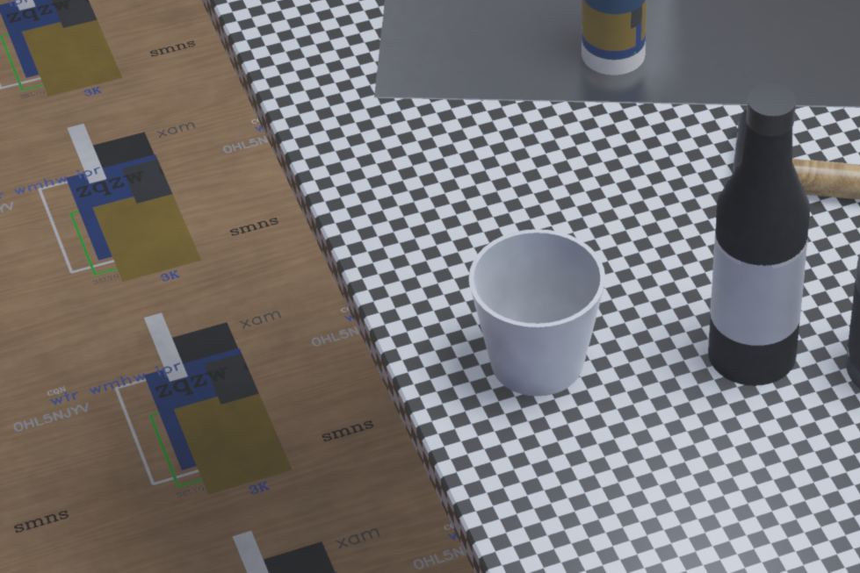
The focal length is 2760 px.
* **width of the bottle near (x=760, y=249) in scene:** 0.06 m
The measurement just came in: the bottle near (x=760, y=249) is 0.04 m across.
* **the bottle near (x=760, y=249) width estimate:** 0.04 m
